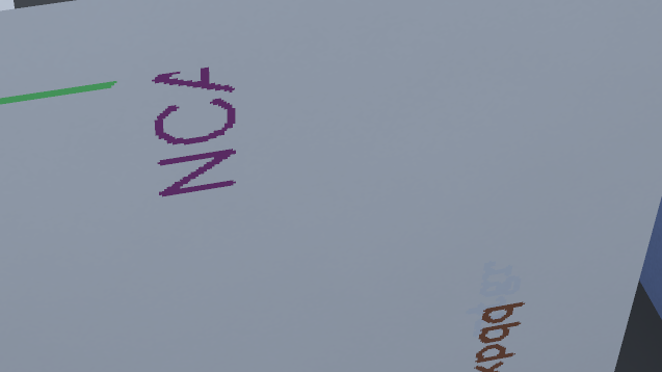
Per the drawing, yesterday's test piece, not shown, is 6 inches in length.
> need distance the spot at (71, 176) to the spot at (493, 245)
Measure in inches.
2.4
